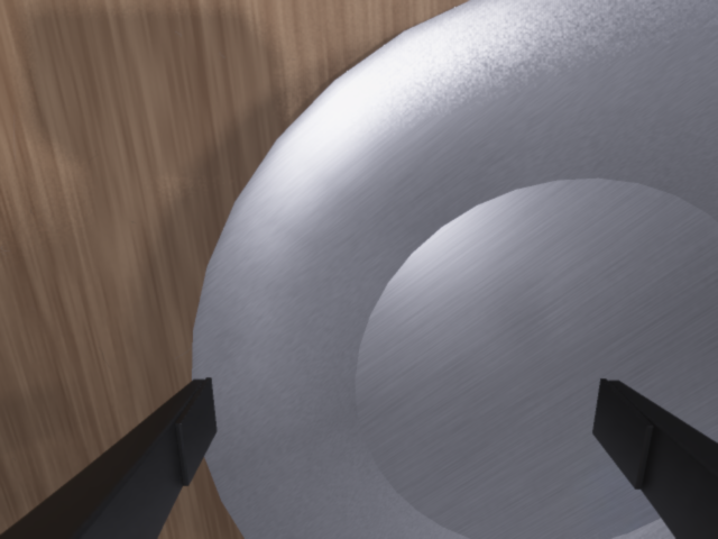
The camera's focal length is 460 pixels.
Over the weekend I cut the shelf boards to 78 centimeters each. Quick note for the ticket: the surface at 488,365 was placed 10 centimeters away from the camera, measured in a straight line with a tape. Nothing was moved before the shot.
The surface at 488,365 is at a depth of 10 centimeters.
